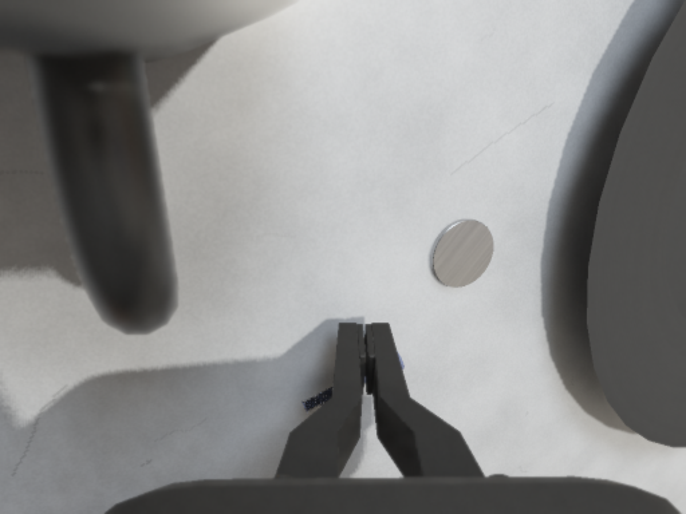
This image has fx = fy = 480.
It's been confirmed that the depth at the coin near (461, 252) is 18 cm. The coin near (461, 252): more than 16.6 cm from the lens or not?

Yes.

